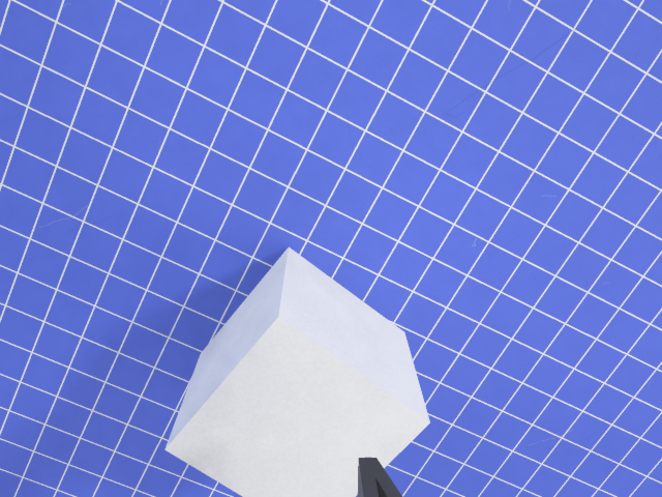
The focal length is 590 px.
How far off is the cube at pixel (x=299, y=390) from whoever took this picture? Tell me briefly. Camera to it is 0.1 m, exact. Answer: From what you told me, 0.1 m.
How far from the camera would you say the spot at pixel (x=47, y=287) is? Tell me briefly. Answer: It's 0.128 m away.
